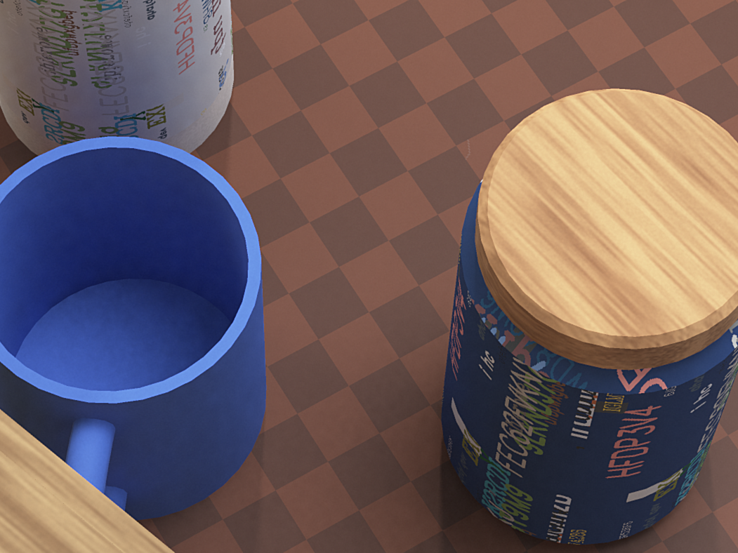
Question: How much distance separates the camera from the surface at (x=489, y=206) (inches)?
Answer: Close to 21.9 inches.

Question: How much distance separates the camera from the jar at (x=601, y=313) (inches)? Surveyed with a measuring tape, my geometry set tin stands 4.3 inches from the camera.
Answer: Estimated at 21.4 inches.

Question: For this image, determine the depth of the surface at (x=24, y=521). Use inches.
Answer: 12.1 inches, roughly.

